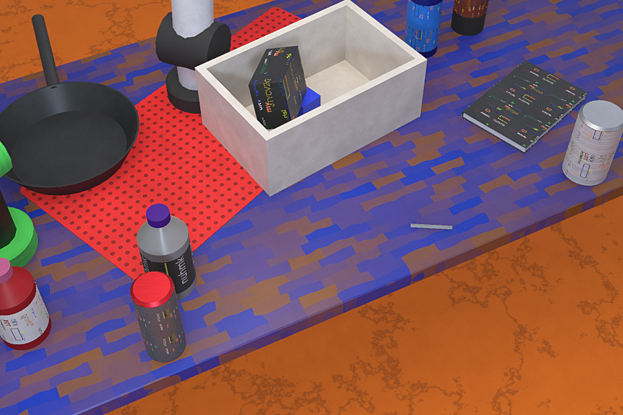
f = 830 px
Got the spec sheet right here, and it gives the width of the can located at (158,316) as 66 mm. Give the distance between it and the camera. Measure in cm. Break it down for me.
Physical span ≈ 6.6 cm (your figure)
Edge pixels: (138, 322), (179, 311)
Span in pixels = sqrt((179 - 138)^2 + (322 - 311)^2) = 42 px
Depth = focal length * physical span / span in pixels = 830 * 6.6 / 42 = 130.4 cm
